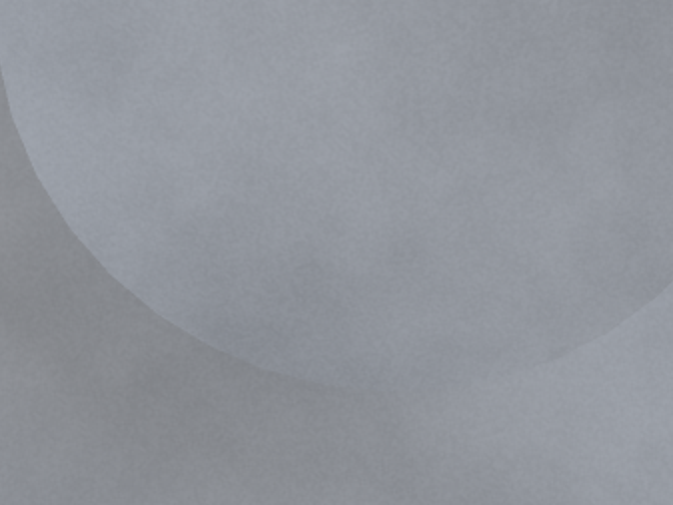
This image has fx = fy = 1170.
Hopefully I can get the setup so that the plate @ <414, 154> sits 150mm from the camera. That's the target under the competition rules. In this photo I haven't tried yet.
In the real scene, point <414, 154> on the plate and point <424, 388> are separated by 46mm, point to point.
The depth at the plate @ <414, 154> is 189mm.
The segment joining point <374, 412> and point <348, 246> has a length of 33mm.
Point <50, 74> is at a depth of 189mm.
